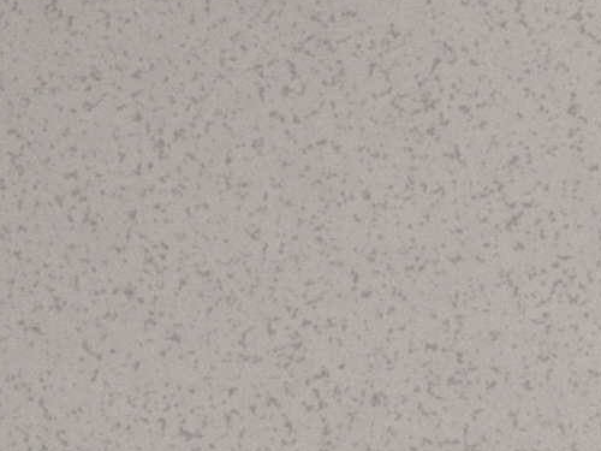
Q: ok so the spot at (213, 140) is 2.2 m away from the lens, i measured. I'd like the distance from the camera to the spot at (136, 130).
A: 2.2 m
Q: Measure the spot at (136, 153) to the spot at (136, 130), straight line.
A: 0.01 m
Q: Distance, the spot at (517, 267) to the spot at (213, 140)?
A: 0.13 m
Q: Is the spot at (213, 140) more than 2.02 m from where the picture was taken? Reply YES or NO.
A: YES
